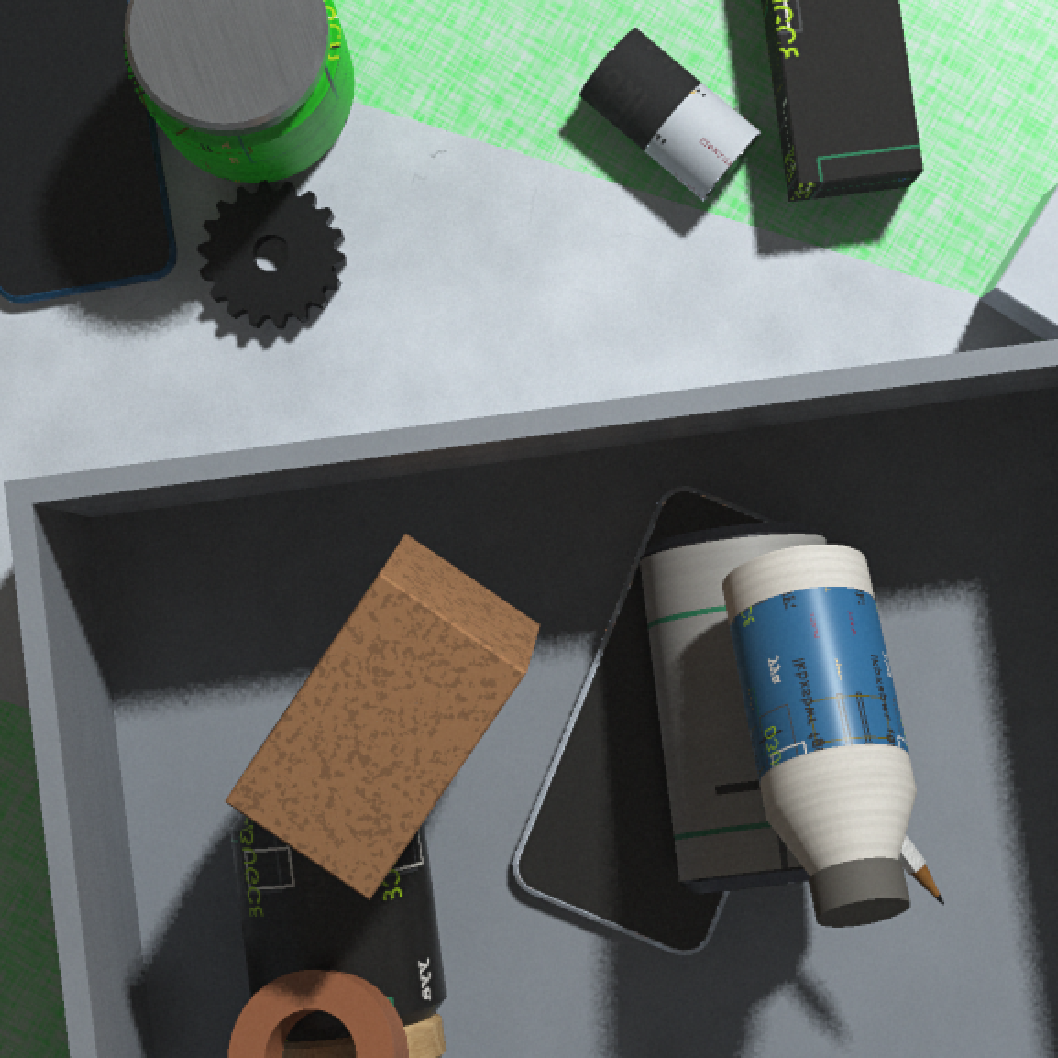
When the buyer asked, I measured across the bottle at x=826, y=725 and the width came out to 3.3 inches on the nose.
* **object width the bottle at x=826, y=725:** 3.3 inches.
